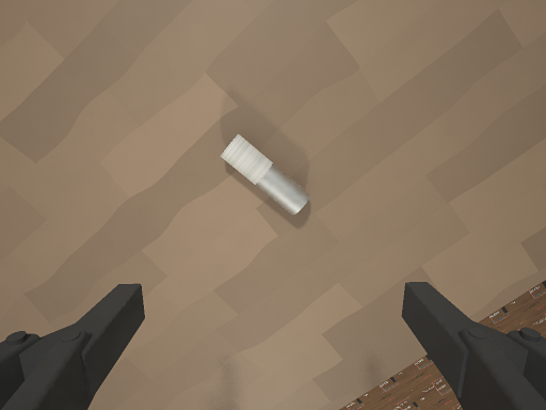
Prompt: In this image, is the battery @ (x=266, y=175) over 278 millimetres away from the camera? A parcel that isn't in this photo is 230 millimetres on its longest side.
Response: No

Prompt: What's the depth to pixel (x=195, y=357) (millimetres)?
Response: 292 millimetres

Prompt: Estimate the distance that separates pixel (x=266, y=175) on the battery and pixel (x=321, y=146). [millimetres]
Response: 51 millimetres

